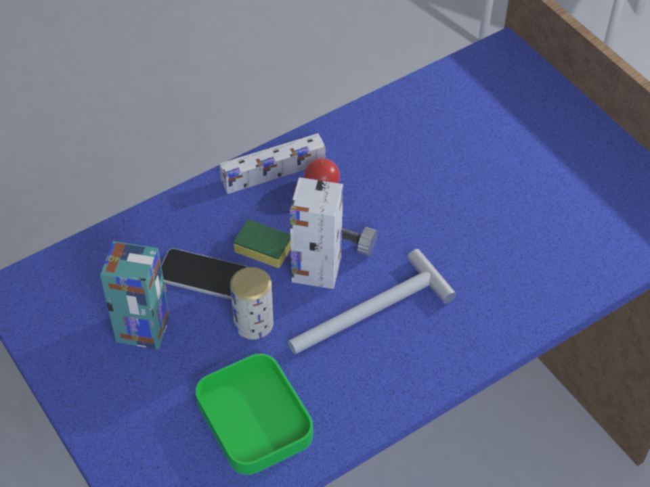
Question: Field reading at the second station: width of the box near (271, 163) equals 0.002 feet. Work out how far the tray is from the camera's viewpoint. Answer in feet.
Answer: 6.4 feet.

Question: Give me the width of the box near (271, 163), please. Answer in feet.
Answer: Roughly 0.2 feet. The 0.002 feet figure must have the wrong number or unit.

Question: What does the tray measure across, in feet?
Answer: Looks like 0.5 feet.

